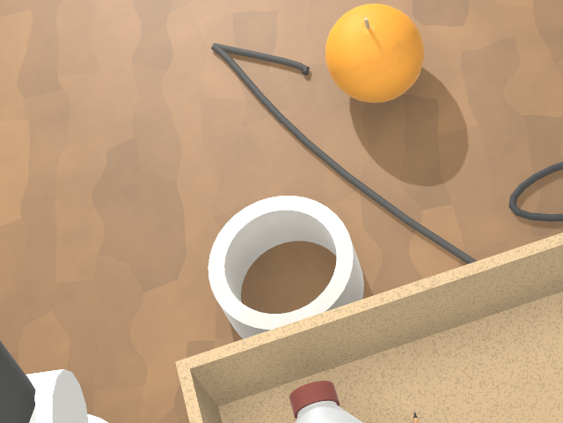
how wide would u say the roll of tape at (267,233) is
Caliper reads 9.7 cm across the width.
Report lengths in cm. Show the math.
Real size: about 9.7 cm (as stated)
Answer: 9.7 cm
